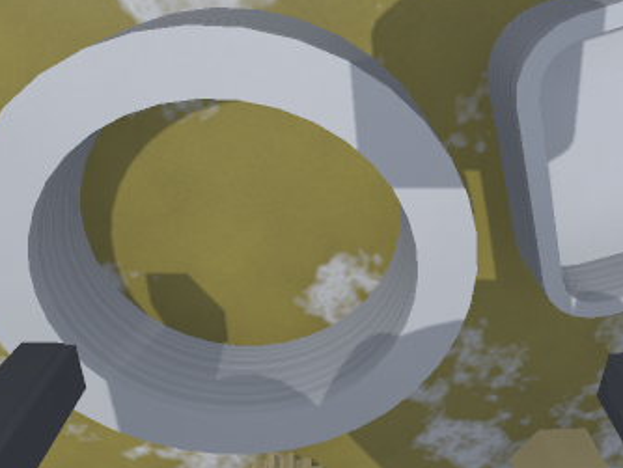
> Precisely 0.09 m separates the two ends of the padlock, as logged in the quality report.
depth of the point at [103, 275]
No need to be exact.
roughly 0.13 m
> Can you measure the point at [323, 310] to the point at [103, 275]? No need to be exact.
roughly 0.06 m
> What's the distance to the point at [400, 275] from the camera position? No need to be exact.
roughly 0.12 m
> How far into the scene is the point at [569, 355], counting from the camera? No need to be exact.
roughly 0.15 m
